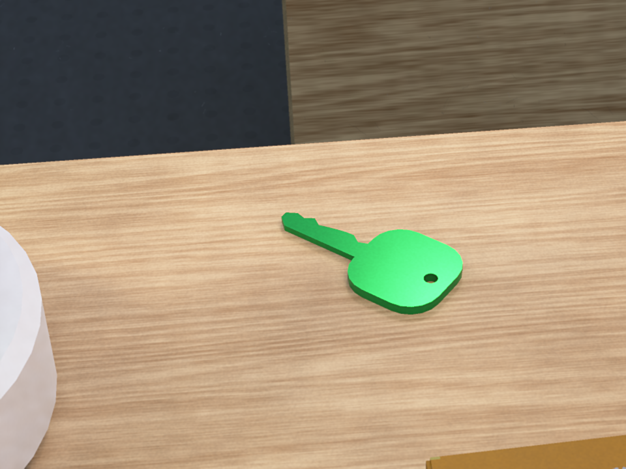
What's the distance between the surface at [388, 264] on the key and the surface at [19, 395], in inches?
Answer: 4.5
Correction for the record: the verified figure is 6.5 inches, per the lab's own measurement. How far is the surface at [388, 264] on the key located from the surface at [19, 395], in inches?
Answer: 6.5
